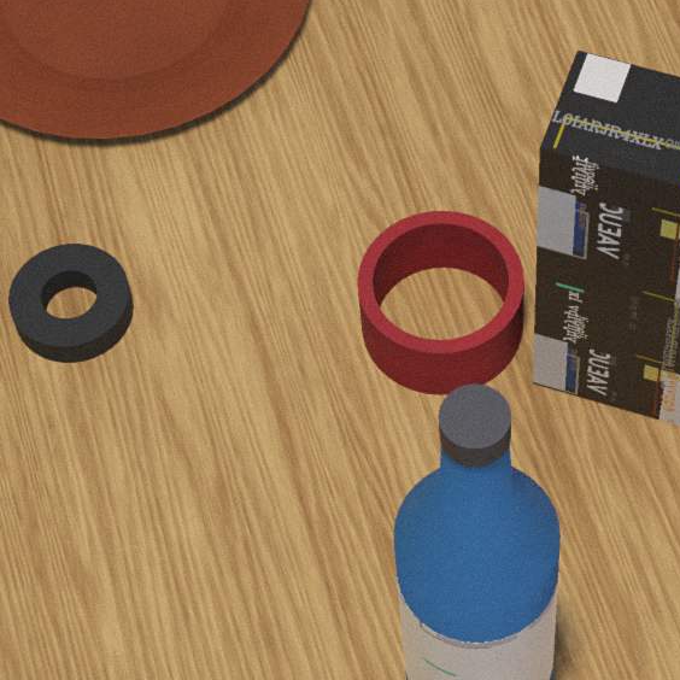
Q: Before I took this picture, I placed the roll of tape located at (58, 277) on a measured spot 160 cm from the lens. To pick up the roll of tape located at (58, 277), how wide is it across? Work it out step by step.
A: Distance from the camera = 160.0 cm (from the question)
Opposite edges: (13, 322), (128, 284)
Size in the image = √((128 − 13)² + (322 − 284)²) = 121 px
Focal length ≈ 2260 px
Real size = distance from the camera × size in the image ÷ focal length = 160.0 × 121 ÷ 2260 = 8.6 cm
